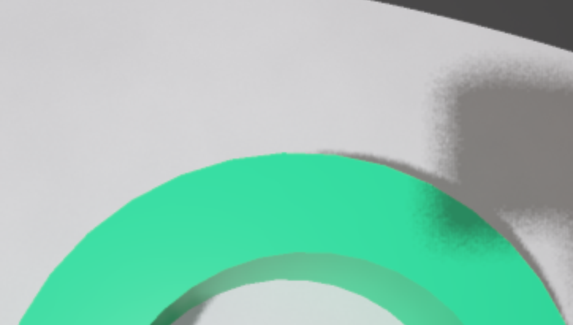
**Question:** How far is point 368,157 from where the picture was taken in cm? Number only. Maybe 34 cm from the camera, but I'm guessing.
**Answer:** 15.3

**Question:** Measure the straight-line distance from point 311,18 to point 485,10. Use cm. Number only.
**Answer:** 5.3

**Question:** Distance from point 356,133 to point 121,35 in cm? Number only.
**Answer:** 6.3

